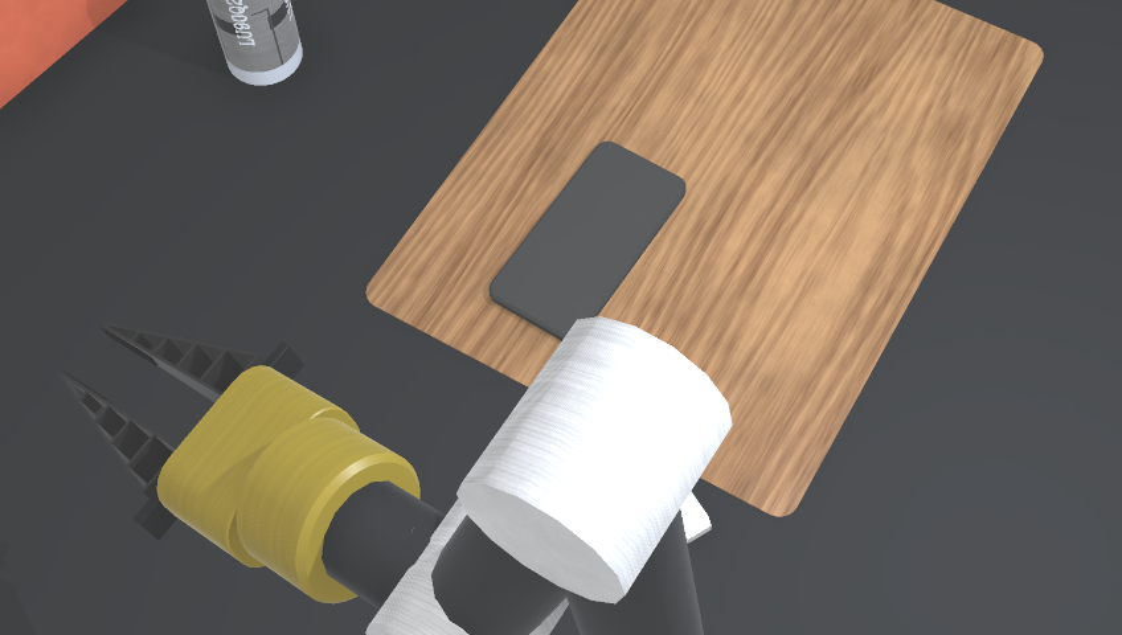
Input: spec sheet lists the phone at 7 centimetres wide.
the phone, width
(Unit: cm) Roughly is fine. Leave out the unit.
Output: 7
